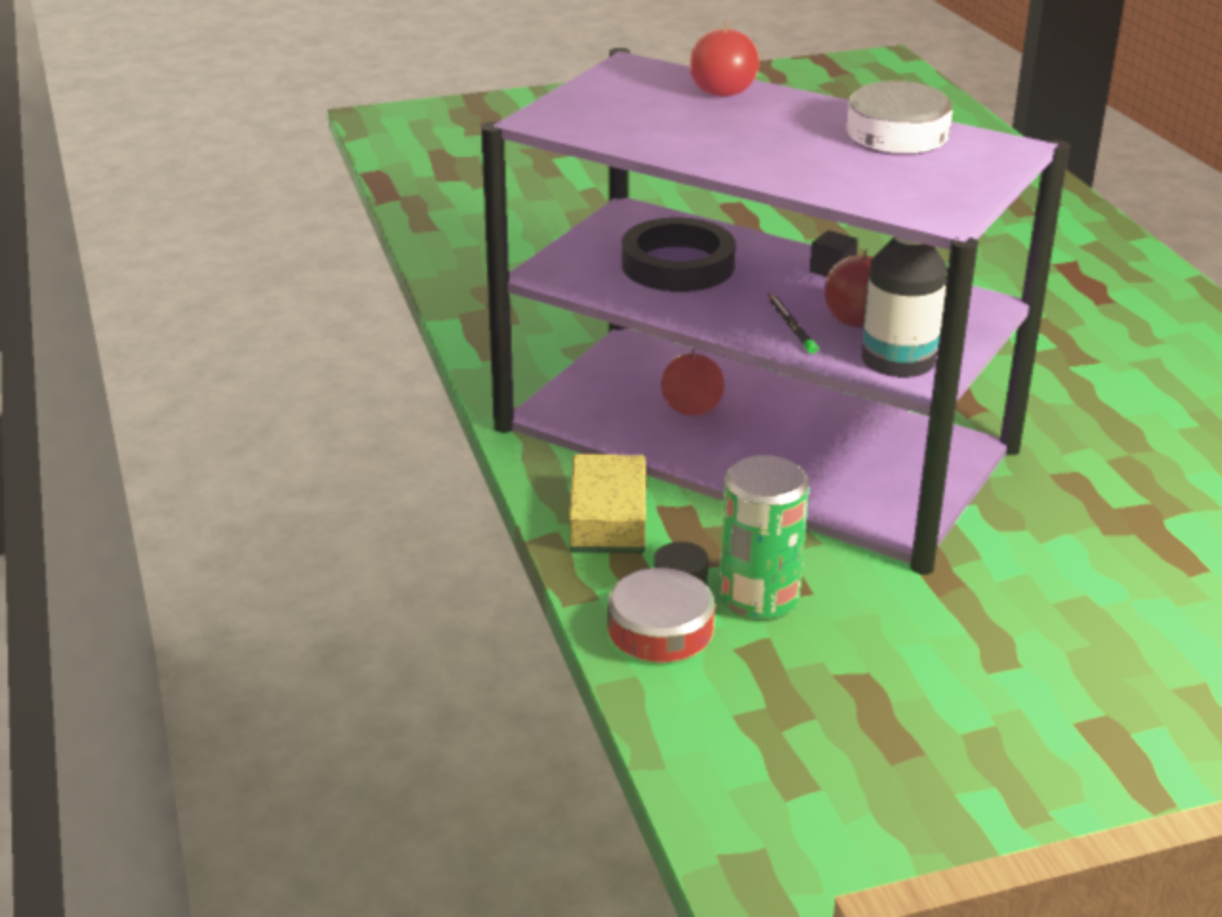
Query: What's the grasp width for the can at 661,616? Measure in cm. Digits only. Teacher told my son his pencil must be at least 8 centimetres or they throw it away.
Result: 8
